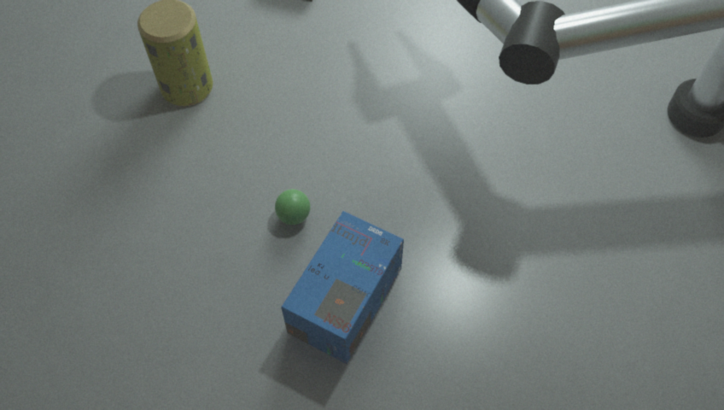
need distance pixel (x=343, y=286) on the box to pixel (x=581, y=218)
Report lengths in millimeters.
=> 299
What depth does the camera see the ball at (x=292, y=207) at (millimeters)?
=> 840
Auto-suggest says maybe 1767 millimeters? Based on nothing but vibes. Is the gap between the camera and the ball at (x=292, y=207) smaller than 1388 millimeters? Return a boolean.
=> true
